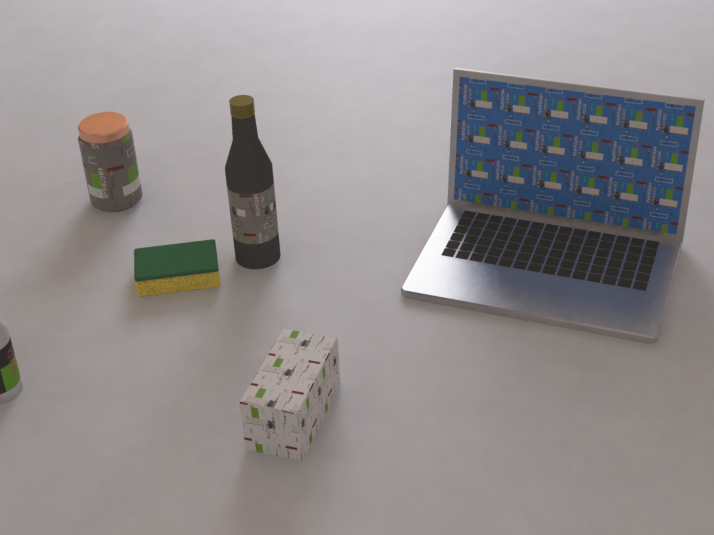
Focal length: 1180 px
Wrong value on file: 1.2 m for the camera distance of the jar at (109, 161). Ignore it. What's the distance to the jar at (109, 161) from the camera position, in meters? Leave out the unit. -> 1.62
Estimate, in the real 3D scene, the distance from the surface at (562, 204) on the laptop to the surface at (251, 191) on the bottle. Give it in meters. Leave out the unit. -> 0.42
